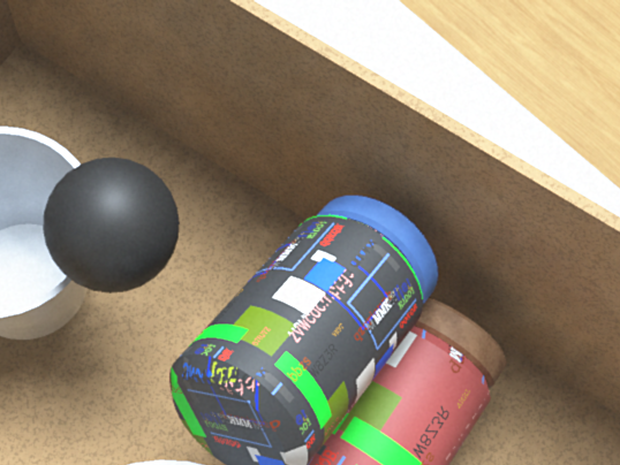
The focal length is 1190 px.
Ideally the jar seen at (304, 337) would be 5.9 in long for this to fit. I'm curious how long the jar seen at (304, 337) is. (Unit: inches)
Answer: 5
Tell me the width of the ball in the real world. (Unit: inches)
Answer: 2.2
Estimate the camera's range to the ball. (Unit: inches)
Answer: 18.5
